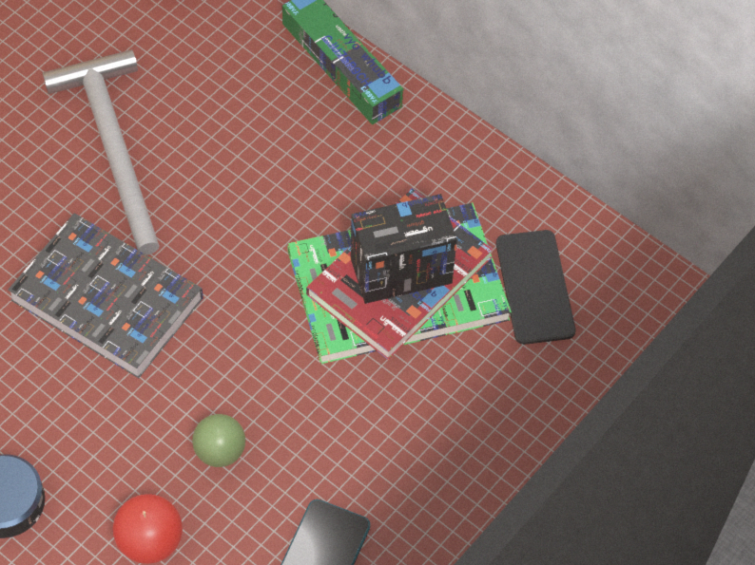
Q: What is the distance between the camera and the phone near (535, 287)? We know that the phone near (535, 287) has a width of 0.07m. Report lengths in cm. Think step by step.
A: True size ≈ 7.0 cm (from the question)
Opposite edges: (506, 293), (564, 281)
Apparent size = √((564 − 506)² + (293 − 281)²) = 59 px
Focal length ≈ 1900 px
Depth = focal length × true size / apparent size = 1900 × 7.0 / 59 = 225.4 cm
